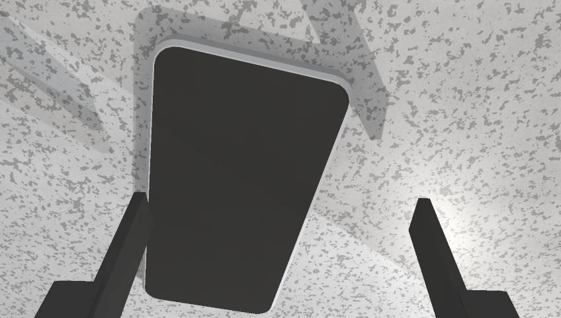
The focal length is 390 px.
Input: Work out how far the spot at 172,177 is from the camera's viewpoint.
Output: Around 164 mm
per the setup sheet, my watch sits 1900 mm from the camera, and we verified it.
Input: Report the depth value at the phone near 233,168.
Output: Around 160 mm
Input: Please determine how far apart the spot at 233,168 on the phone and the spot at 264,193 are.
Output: Around 18 mm
